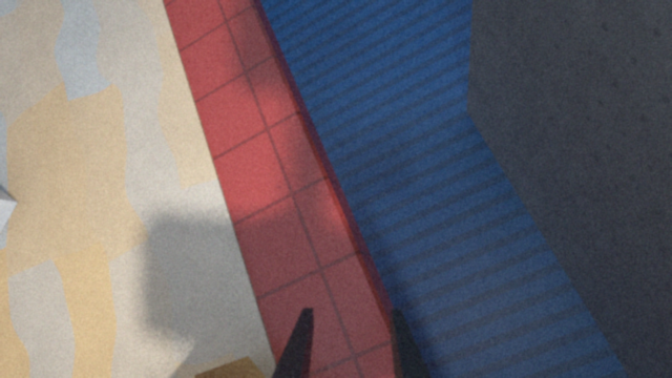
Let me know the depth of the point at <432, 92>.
1.004 m
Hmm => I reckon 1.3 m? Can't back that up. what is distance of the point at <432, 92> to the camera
1.004 m
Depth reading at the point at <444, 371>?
0.845 m
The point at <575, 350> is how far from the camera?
0.781 m
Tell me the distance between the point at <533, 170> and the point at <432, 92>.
0.399 m
